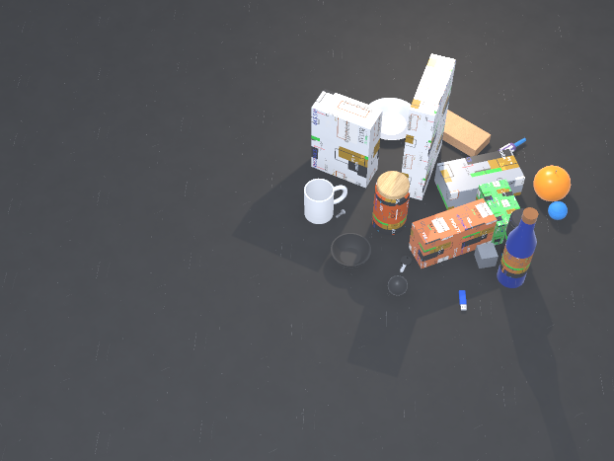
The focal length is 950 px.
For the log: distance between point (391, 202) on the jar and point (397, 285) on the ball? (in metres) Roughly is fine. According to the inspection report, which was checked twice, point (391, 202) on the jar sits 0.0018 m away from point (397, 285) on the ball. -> That 0.0018 m doesn't fit this picture. I'd estimate 0.2 m.
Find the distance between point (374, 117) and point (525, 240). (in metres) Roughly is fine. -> 0.4 m
